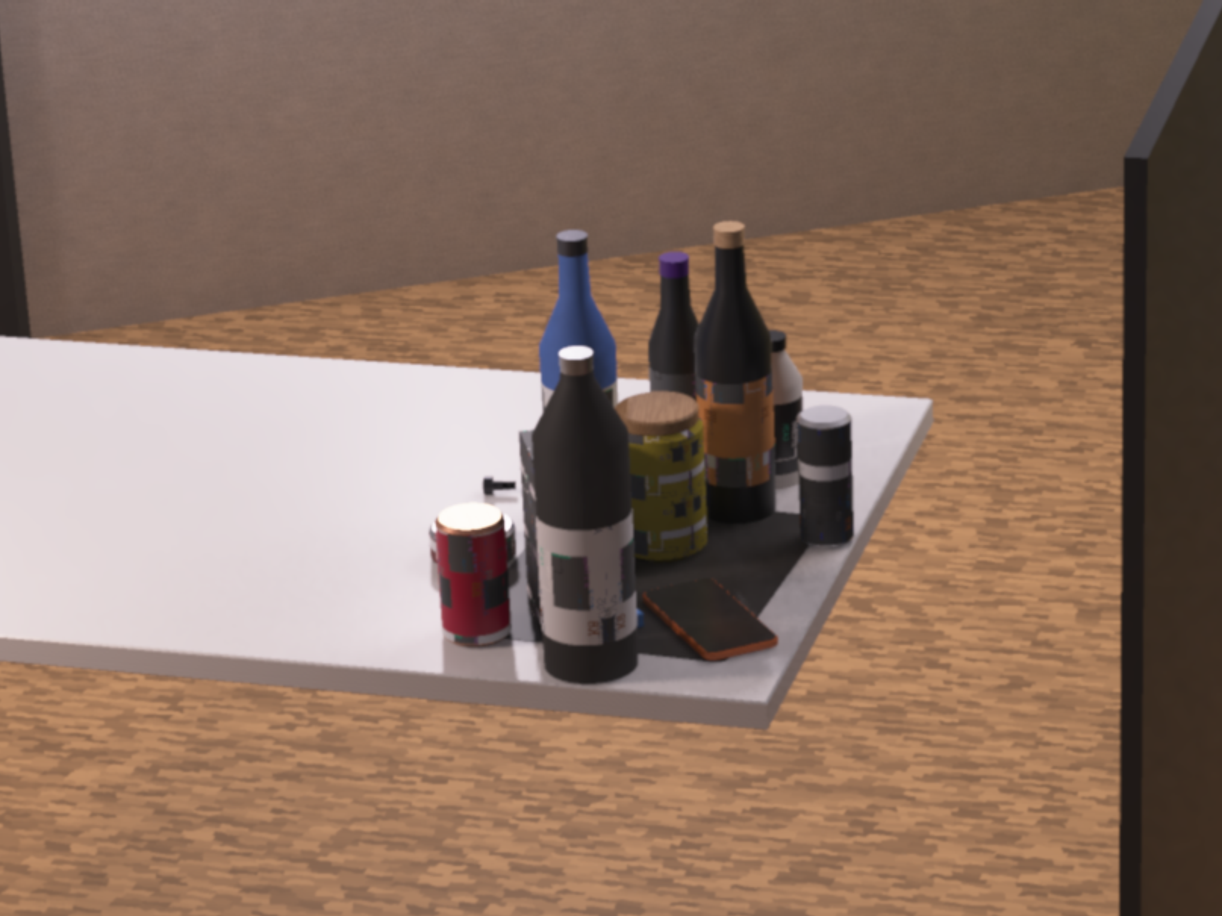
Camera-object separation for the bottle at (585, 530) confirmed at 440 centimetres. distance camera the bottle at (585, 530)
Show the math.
Depth ~ 440.0 cm (given)
So the depth is 440.0 cm.
